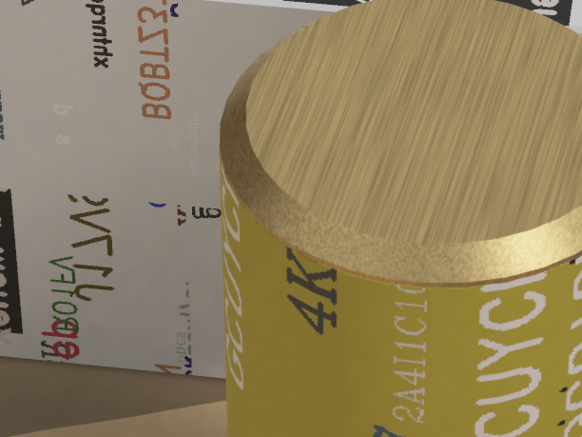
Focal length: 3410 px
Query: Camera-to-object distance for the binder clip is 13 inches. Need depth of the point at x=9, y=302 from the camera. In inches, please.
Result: around 25.1 inches
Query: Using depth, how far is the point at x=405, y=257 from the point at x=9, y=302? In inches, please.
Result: around 6.4 inches
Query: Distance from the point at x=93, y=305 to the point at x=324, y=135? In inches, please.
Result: around 5.4 inches
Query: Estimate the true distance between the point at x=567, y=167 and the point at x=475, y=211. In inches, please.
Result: around 0.7 inches
